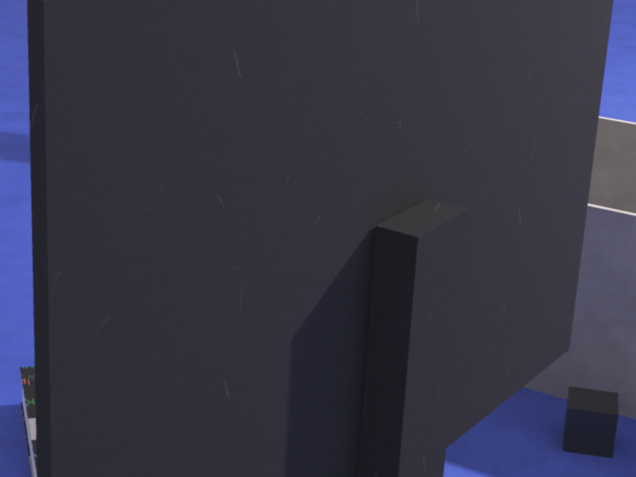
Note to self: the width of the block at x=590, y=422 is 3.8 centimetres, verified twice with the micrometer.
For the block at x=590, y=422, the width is 3.8 centimetres.
